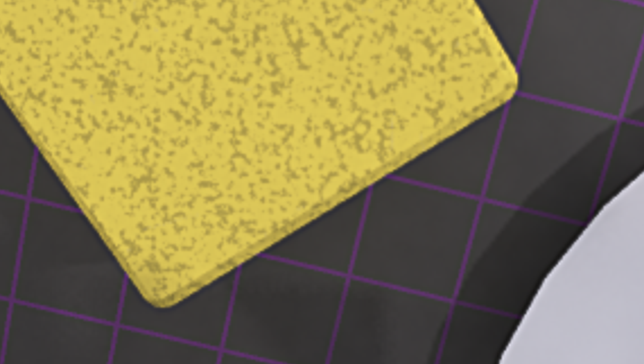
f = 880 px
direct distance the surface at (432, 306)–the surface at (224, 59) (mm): 72
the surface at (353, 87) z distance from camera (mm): 138
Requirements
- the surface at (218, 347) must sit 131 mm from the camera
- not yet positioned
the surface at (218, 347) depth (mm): 187
